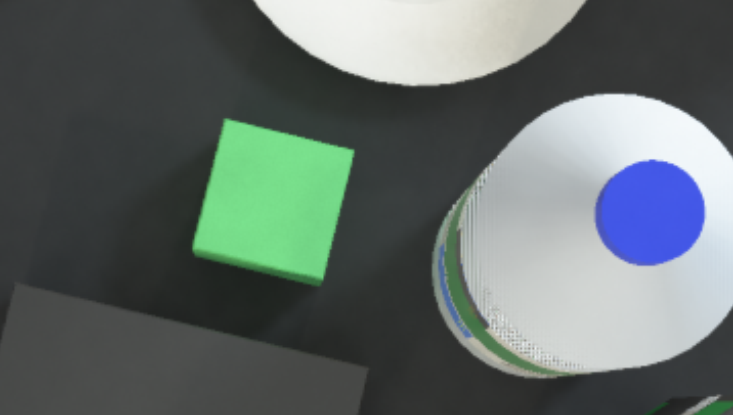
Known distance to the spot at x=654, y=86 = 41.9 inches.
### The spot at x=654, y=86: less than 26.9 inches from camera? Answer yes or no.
no

